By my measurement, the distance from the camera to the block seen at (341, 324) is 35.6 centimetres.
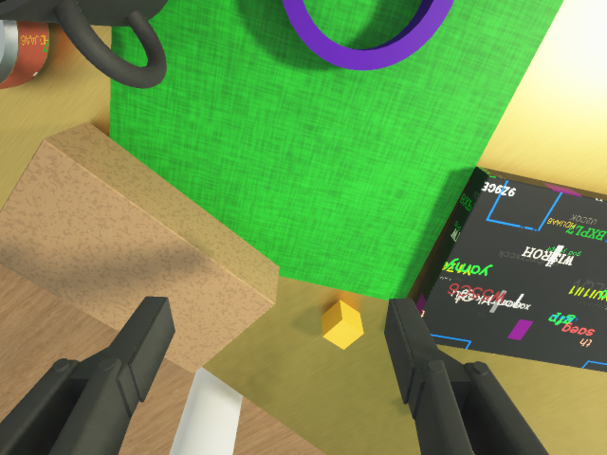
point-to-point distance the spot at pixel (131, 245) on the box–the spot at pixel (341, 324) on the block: 20.9 centimetres
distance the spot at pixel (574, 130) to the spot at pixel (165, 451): 283.1 centimetres
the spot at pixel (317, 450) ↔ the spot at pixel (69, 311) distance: 174.7 centimetres
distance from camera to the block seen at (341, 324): 35.6 centimetres
